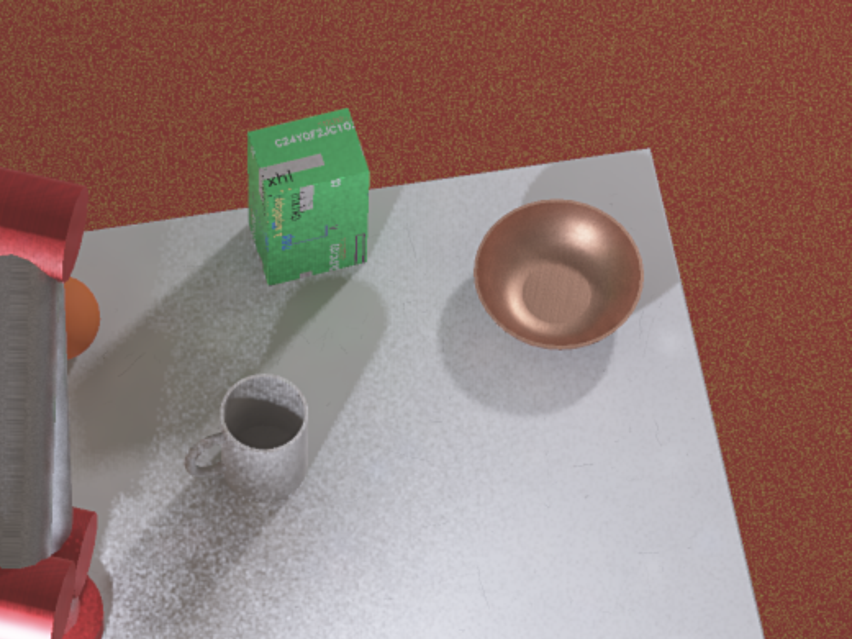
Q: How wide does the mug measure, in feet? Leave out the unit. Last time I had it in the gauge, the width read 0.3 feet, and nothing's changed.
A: 0.3
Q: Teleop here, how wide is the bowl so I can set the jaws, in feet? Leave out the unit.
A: 0.5
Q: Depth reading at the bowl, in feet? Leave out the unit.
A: 14.6
